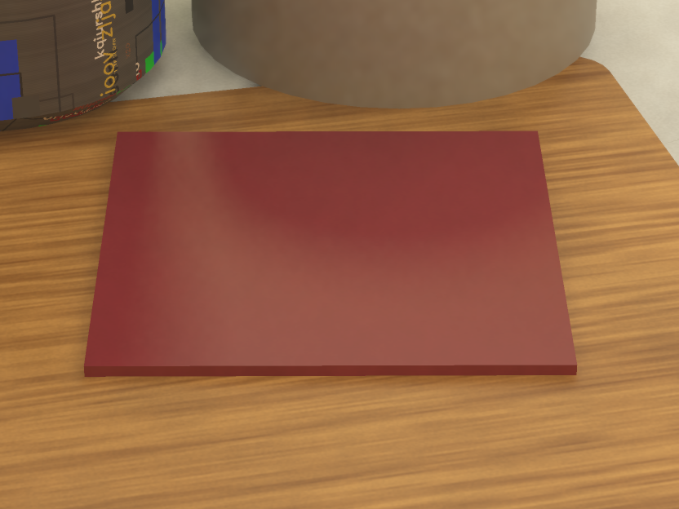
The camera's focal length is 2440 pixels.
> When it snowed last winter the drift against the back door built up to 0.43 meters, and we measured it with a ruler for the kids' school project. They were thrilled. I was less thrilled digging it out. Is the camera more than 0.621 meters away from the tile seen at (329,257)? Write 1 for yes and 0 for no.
0
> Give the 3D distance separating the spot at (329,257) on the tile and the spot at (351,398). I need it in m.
0.048 meters
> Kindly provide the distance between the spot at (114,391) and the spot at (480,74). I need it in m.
0.142 meters
